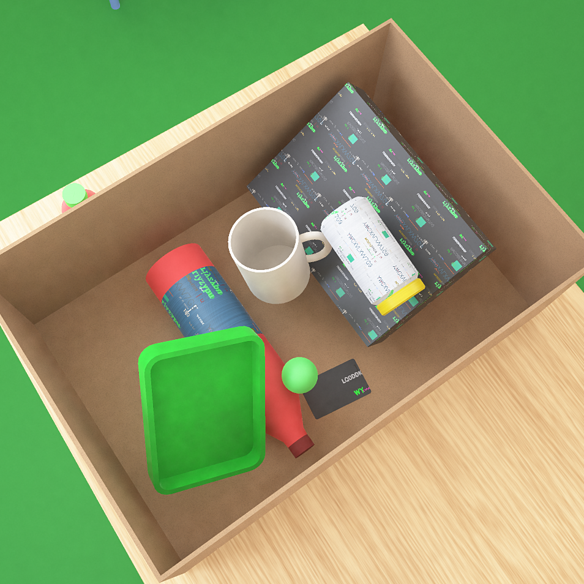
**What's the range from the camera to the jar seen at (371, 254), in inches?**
33.2 inches

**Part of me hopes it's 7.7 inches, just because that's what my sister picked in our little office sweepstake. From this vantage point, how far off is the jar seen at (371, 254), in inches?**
33.2 inches

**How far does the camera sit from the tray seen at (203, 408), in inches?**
34.2 inches

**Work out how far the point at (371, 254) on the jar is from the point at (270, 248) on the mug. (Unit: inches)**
7.4 inches

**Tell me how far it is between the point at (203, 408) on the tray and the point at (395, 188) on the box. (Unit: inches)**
14.2 inches

